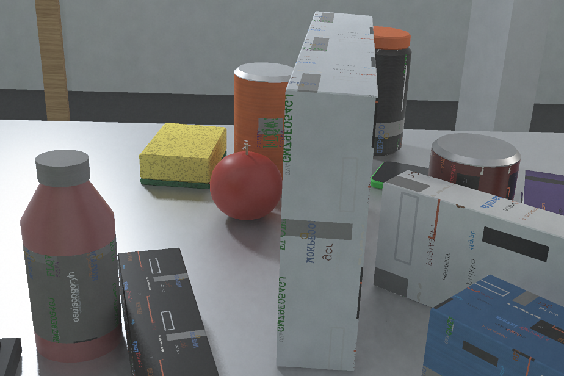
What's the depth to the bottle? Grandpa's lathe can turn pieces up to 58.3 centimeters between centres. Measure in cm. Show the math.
True size ≈ 13.7 cm
Endpoints: (61, 149), (78, 361)
Size in pixels = √((78 - 61)² + (361 - 149)²) = 213 px
Focal length ≈ 730 px
Distance from the camera = focal length · true size / size in pixels = 730 · 13.7 / 213 = 47.0 cm
